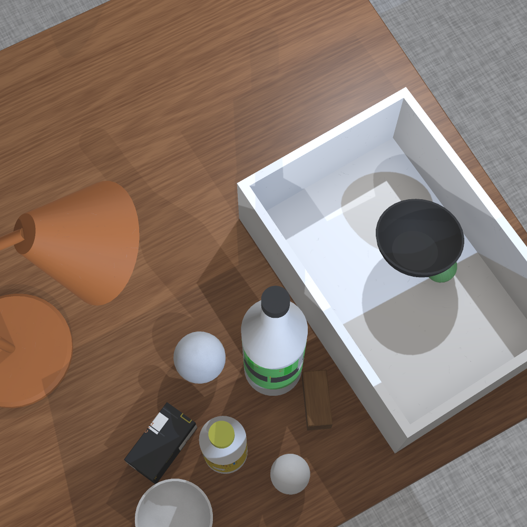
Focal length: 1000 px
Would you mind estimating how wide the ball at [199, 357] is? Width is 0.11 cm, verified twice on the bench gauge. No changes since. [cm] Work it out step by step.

0.11 cm can't be right, so I'll go by the picture.
Distance ≈ 127.1 cm
Edges: (173, 357), (225, 357)
Size in pixels = 225 - 173 = 52 px
Real size = distance × size in pixels / focal length = 127.1 × 52 / 1000 = 6.6 cm
